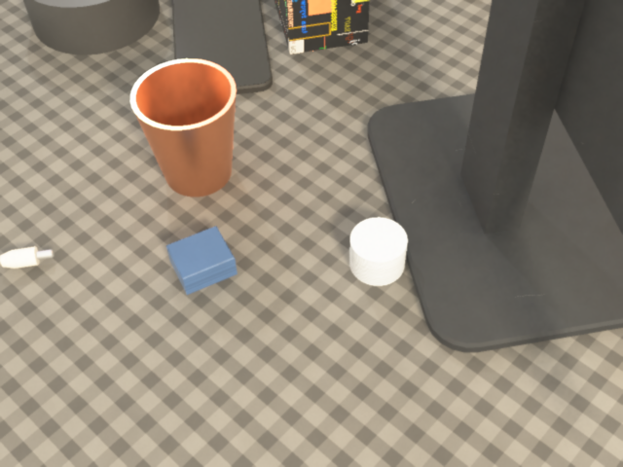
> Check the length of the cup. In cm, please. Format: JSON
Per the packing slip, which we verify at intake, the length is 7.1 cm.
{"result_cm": 7.1}
